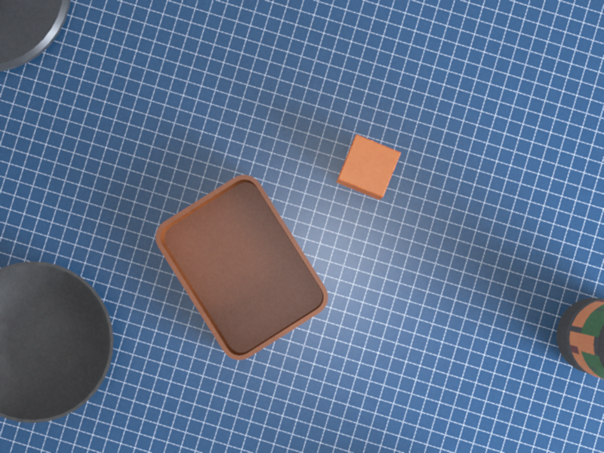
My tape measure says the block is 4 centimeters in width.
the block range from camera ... 92 centimeters
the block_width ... 4 centimeters
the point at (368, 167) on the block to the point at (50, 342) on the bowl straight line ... 31 centimeters
